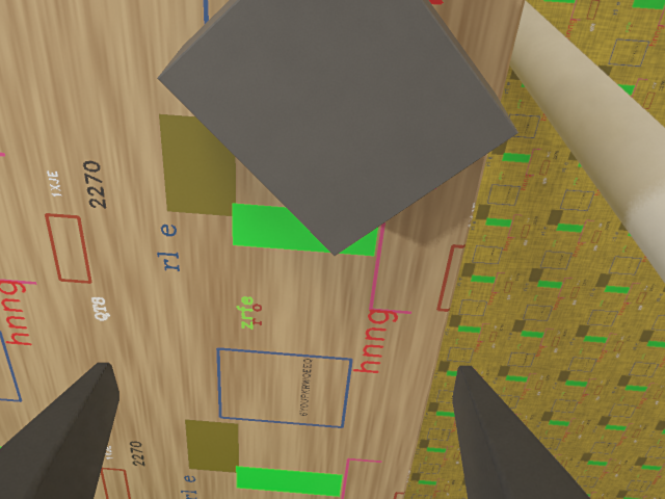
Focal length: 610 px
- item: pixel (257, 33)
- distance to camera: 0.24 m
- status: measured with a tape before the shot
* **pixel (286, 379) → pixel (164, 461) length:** 0.14 m
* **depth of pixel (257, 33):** 0.24 m
